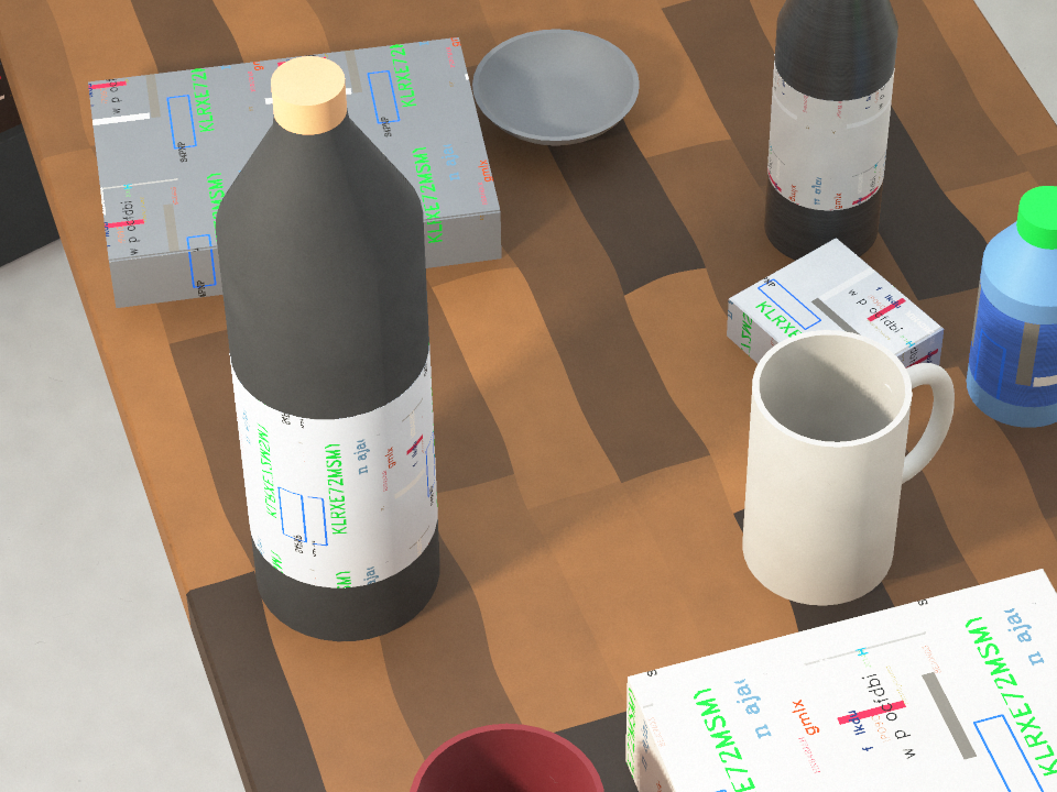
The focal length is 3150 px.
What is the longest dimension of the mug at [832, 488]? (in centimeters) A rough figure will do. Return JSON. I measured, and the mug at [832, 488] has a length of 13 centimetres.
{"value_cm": 13}
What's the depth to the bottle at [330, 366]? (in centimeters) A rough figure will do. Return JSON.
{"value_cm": 132}
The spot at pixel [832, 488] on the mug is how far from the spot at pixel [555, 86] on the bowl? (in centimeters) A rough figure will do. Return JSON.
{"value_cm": 39}
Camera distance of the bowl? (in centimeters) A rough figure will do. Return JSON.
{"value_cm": 170}
